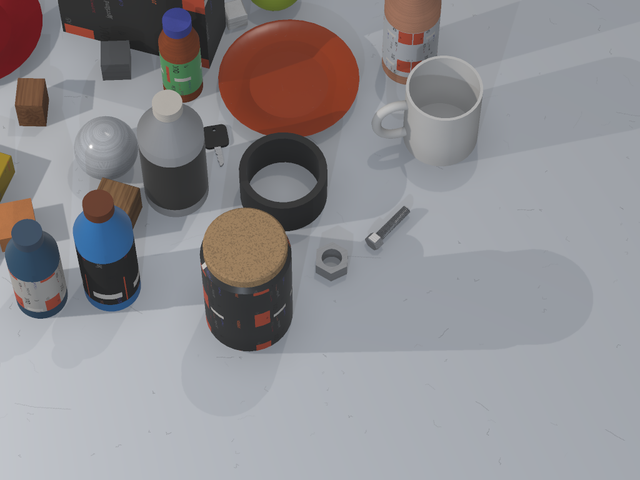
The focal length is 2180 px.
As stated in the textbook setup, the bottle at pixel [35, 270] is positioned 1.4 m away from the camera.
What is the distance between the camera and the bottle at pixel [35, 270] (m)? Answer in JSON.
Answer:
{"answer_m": 1.4}
